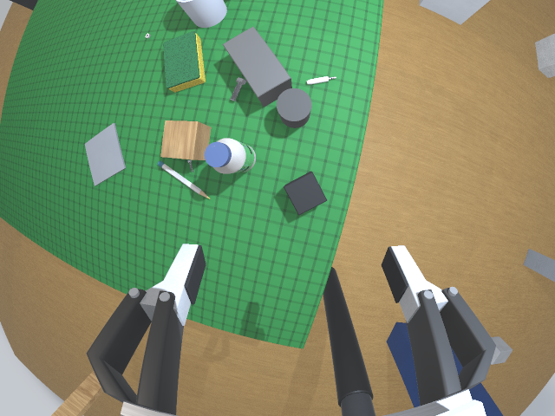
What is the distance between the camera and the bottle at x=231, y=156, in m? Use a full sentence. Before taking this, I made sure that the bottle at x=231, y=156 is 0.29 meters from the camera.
Seen from the camera, the bottle at x=231, y=156 lies at a depth of 0.29m.

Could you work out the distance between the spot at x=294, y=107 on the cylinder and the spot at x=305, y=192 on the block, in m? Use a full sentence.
The spot at x=294, y=107 on the cylinder and the spot at x=305, y=192 on the block are 0.125m apart.

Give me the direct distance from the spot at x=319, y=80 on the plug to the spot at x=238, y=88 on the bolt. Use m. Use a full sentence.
The spot at x=319, y=80 on the plug and the spot at x=238, y=88 on the bolt are 0.138m apart.

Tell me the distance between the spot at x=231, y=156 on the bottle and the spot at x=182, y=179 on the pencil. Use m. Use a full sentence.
The straight-line distance between the spot at x=231, y=156 on the bottle and the spot at x=182, y=179 on the pencil is 0.17m.

